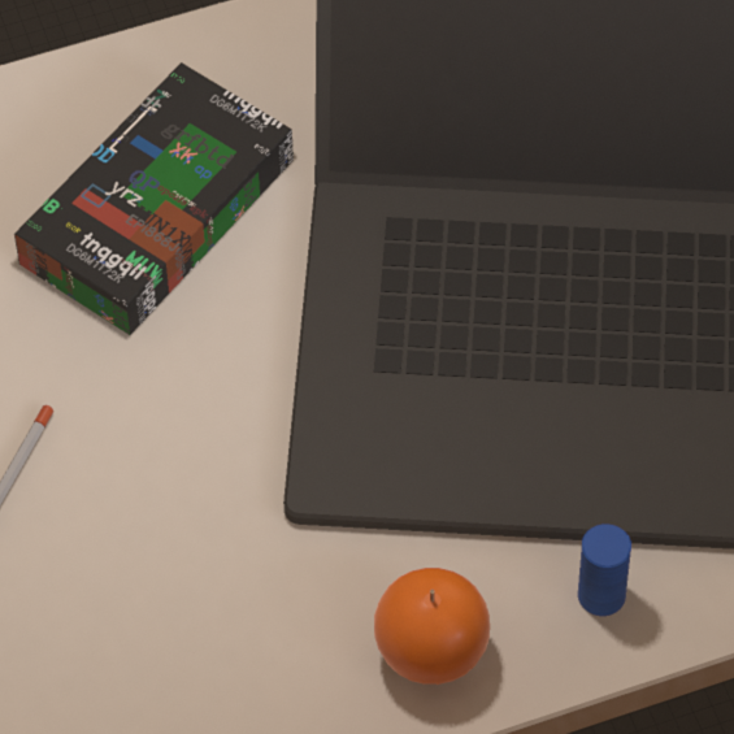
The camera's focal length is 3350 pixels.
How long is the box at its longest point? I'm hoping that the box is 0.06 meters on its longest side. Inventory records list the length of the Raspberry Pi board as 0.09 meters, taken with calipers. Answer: 0.17 meters.
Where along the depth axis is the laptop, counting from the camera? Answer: 2.04 meters.
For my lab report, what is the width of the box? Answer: 0.09 meters.
